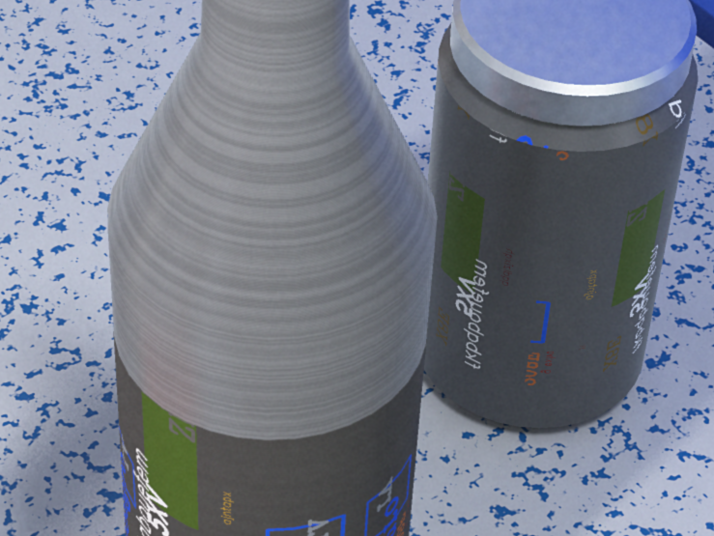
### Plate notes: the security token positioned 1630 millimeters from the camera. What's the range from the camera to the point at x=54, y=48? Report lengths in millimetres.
829 millimeters

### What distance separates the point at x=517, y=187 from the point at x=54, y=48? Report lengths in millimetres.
266 millimeters

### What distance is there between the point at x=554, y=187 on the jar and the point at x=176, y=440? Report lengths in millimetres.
162 millimeters

